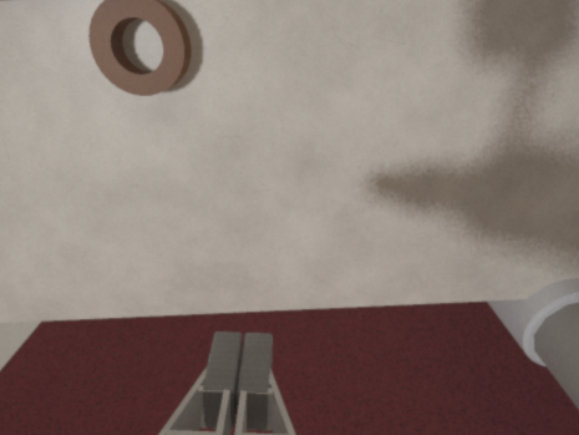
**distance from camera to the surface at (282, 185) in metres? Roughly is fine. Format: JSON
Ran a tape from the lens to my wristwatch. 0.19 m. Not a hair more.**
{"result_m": 0.29}

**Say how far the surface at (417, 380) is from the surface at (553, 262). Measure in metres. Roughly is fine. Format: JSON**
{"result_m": 0.27}

